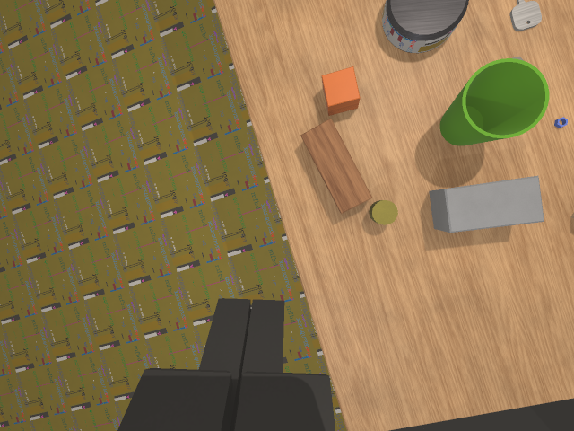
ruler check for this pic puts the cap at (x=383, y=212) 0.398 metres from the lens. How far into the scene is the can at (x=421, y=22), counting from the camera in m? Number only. 0.376
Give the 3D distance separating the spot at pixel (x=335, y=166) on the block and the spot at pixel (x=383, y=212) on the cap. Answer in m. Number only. 0.09
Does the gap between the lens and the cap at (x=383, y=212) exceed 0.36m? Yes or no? yes
